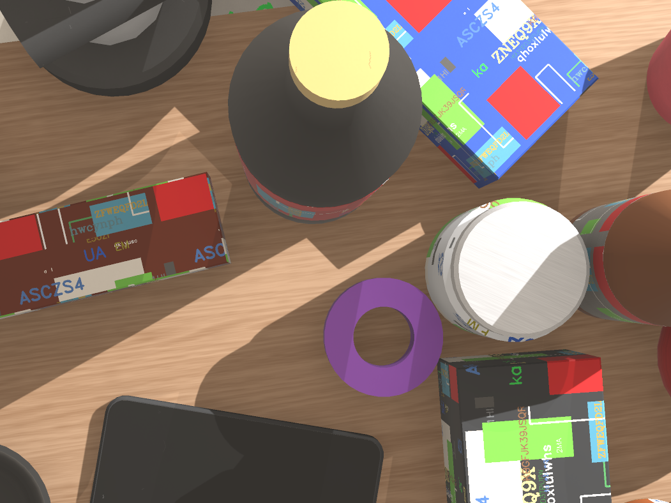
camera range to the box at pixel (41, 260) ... 63.1 centimeters.
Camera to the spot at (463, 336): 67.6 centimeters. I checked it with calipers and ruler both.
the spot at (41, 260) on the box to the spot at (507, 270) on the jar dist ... 23.4 centimeters.
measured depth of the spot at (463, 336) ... 67.6 centimeters.
